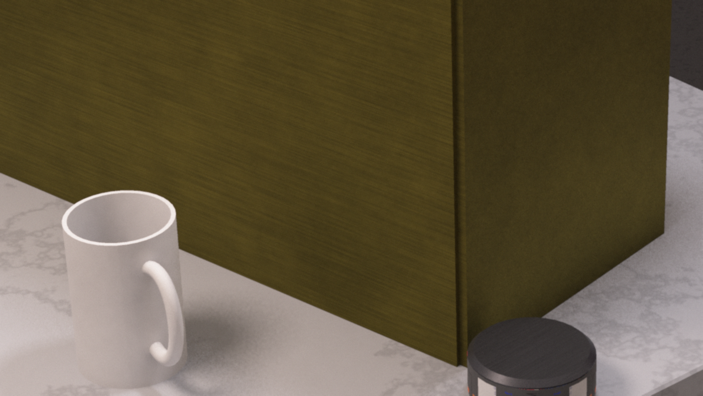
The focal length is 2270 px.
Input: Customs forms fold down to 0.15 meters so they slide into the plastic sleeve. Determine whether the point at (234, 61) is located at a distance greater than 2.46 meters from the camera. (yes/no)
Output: no
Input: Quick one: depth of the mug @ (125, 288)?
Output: Depth: 1.5 meters.
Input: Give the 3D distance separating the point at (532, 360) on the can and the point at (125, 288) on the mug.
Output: I'd say 0.27 meters.
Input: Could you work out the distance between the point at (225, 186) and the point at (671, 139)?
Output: Just about 0.4 meters.
